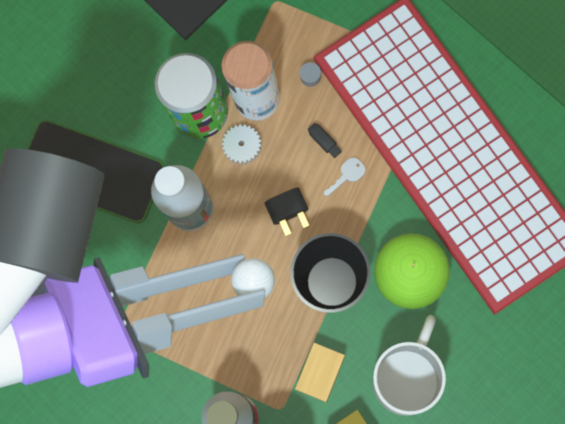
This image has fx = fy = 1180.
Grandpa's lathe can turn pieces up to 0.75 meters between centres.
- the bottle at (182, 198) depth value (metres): 1.22
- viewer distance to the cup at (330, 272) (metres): 1.32
